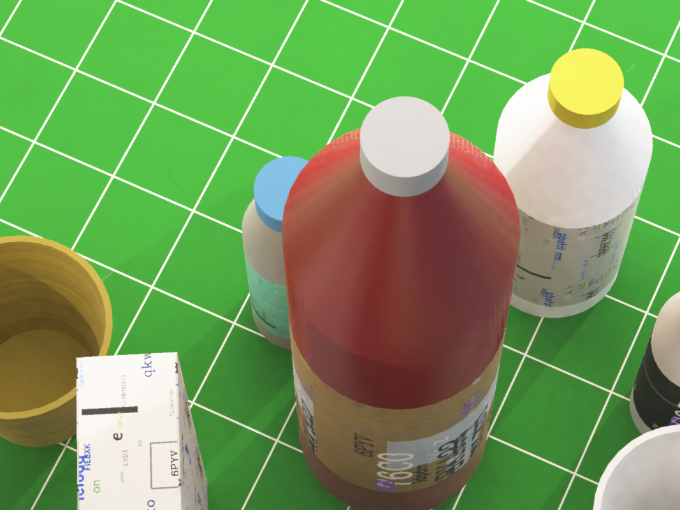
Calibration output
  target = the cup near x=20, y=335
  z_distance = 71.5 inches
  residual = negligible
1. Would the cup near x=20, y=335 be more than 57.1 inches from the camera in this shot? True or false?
true
